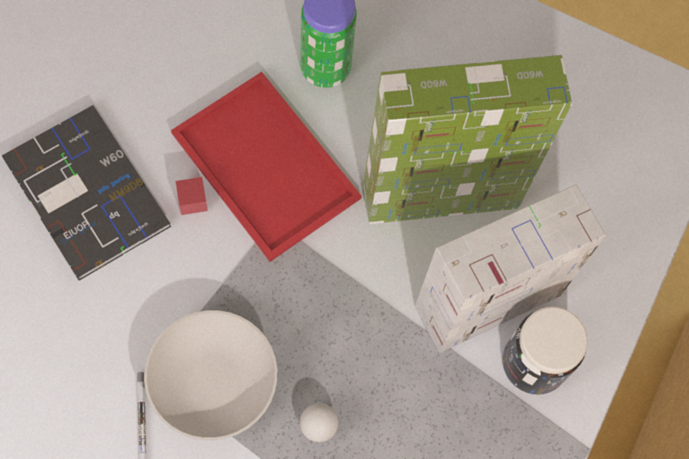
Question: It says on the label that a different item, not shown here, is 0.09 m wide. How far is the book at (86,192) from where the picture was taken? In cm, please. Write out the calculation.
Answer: True size ~ 12.4 cm
Opposite edges: (41, 219), (130, 163)
Size in pixels = sqrt((130 - 41)**2 + (219 - 163)**2) = 105 px
Focal length ~ 1210 px
Depth = focal length * true size / size in pixels = 1210 * 12.4 / 105 = 142.9 cm
